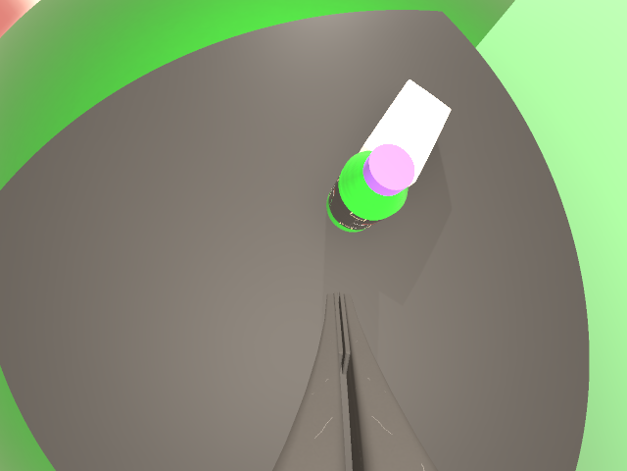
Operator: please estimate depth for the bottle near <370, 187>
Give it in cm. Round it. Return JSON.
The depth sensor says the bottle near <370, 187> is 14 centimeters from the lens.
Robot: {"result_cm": 14}
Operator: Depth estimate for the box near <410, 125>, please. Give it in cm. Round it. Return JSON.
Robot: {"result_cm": 20}
